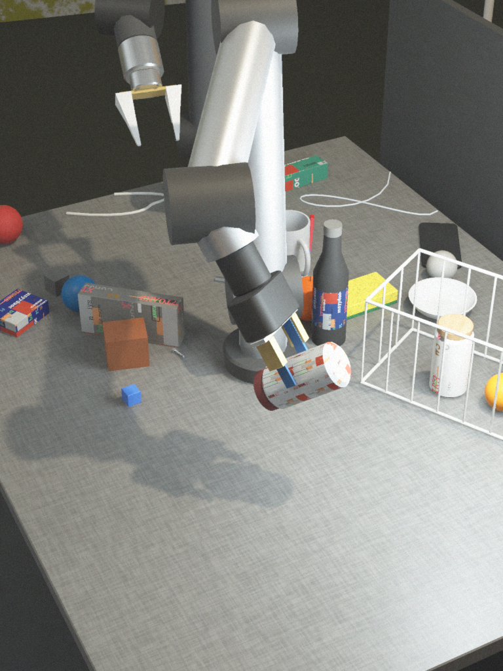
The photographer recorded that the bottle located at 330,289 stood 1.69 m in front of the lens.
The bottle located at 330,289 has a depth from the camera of 1.69 m.
